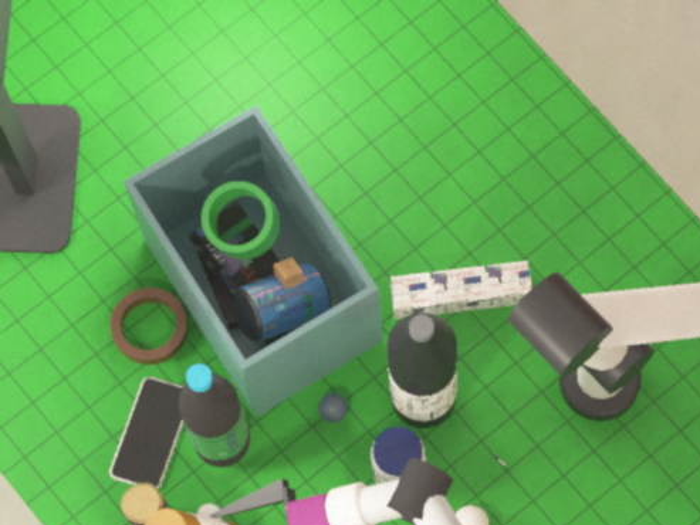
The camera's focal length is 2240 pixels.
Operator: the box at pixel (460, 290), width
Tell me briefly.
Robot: Maybe 0.05 m.
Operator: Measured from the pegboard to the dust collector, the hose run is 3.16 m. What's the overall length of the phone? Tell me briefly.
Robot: Somewhere around 0.14 m.
